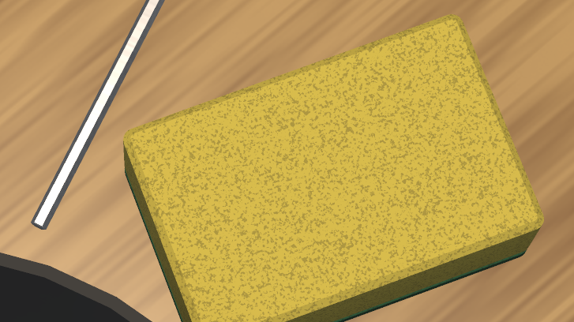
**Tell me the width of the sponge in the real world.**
0.069 meters

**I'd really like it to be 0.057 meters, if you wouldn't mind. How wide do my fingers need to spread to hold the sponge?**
Close to 0.069 meters.

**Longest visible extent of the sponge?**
around 0.099 meters

